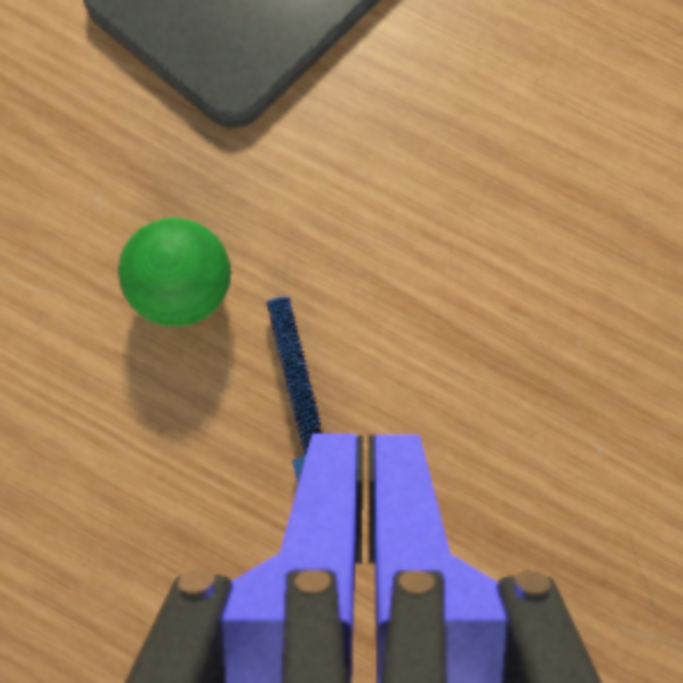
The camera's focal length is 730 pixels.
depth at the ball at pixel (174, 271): 19.7 cm
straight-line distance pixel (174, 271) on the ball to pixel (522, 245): 11.2 cm
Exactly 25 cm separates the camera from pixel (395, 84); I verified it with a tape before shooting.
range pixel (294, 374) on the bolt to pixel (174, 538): 5.8 cm
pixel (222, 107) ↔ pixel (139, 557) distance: 14 cm
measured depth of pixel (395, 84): 25 cm
